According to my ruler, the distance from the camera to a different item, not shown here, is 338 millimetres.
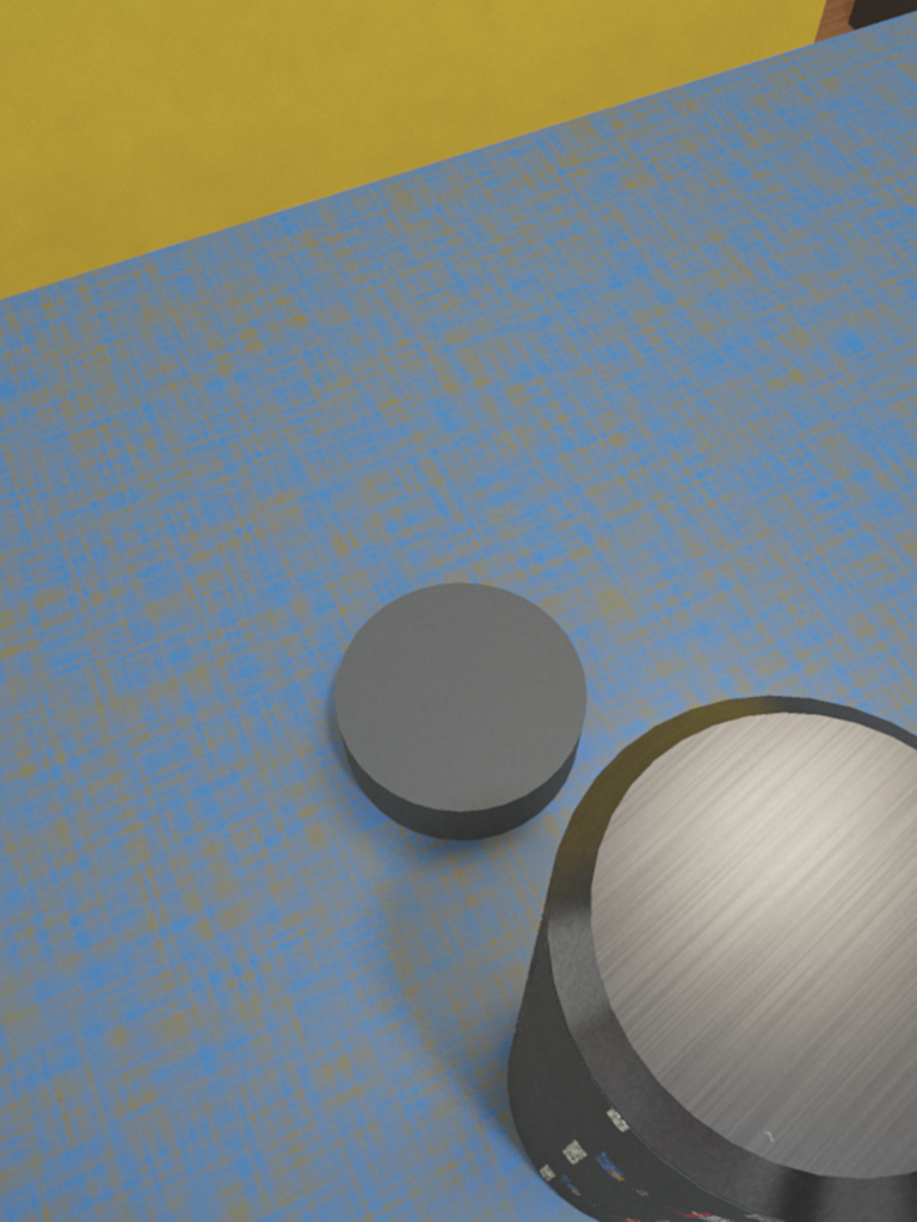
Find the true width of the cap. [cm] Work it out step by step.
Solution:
Distance ≈ 24.4 cm
Opposite edges: (343, 741), (584, 680)
Size in the image = √((584 - 343)² + (741 - 680)²) = 249 px
Focal length ≈ 1100 px
Physical size = distance × size in the image / focal length = 24.4 × 249 / 1100 = 5.5 cm
